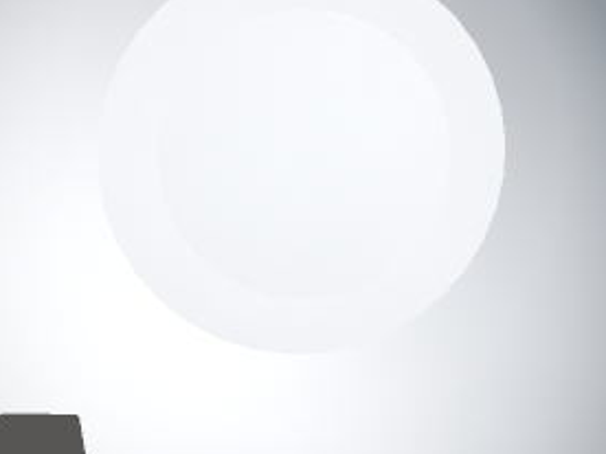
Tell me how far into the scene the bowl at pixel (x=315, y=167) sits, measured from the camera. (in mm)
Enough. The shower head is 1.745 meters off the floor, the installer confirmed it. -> 197 mm
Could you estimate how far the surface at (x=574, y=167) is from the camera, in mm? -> 194 mm
